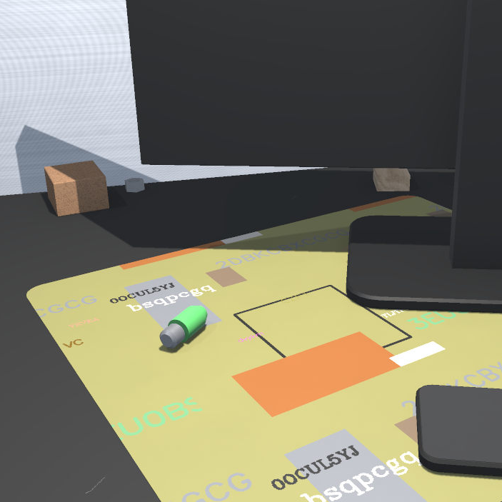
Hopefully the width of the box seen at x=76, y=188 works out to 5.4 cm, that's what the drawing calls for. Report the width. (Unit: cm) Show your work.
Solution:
Depth: about 73.7 cm
Endpoints: (48, 192), (106, 183)
Apparent size = sqrt((106 - 48)^2 + (192 - 183)^2) = 59 px
Focal length: about 740 px
Real size = depth * apparent size / focal length = 73.7 * 59 / 740 = 5.9 cm
